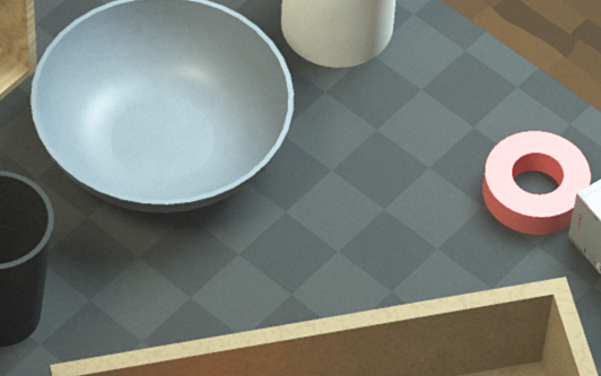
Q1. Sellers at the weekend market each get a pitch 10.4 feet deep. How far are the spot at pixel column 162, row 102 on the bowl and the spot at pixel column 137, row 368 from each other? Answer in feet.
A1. 0.8

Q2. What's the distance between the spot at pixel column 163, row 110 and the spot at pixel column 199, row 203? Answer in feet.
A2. 0.3

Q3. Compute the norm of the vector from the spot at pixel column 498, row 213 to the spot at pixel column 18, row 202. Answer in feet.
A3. 1

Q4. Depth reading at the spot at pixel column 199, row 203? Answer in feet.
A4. 6.3

